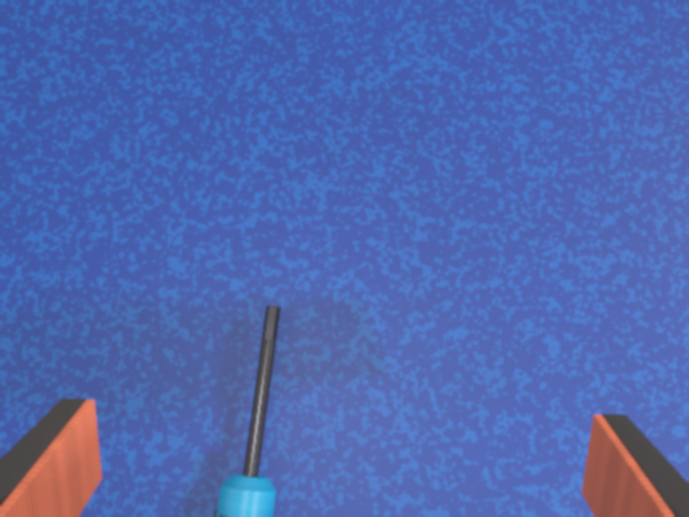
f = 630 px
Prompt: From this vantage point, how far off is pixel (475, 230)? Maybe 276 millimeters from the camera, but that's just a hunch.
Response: 202 millimeters.

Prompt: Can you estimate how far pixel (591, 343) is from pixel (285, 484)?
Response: 101 millimeters.

